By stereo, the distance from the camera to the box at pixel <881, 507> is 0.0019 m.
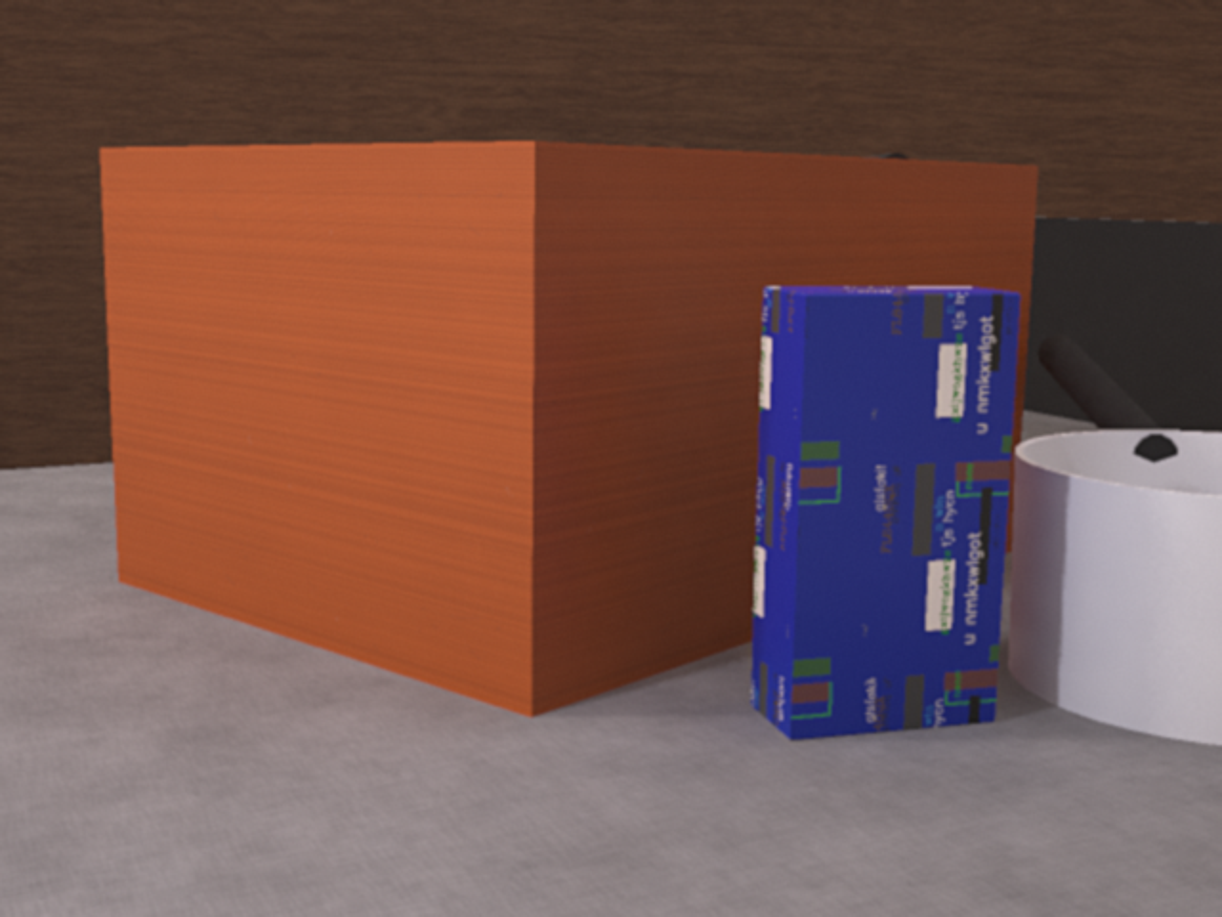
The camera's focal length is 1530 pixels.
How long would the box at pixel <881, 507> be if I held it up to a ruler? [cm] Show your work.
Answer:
0.0019 m can't be right, so I'll go by the picture.
Distance from the camera ≈ 56.9 cm
Edges: (877, 733), (891, 286)
Size in pixels = √((891 − 877)² + (733 − 286)²) = 447 px
Physical size = distance from the camera × size in pixels ÷ focal length = 56.9 × 447 ÷ 1530 = 16.6 cm
